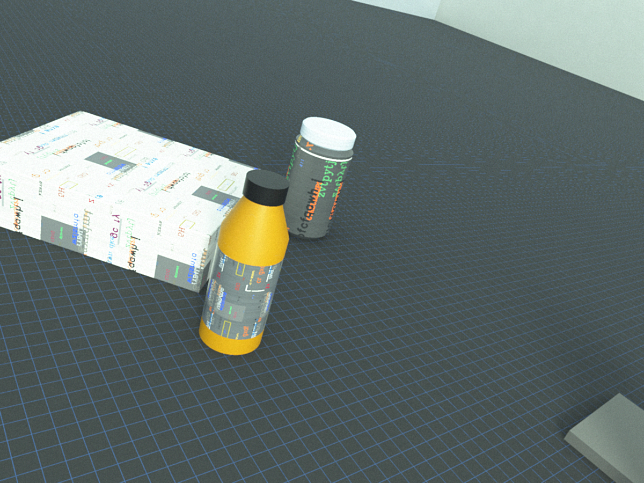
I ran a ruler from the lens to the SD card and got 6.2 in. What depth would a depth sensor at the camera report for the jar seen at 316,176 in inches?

22.3 in

